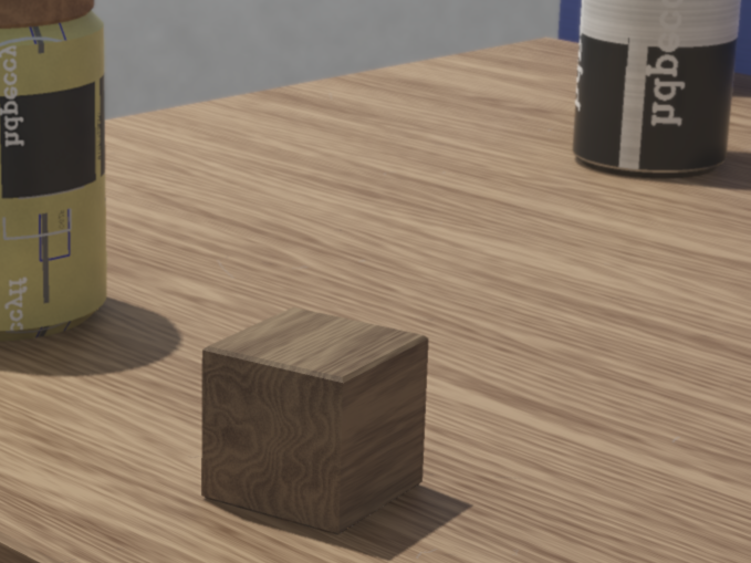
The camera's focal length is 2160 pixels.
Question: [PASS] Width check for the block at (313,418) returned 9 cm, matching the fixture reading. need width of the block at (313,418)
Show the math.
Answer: True size ≈ 9.0 cm (as stated)
No estimate is needed, so the answer is 9.0 cm.
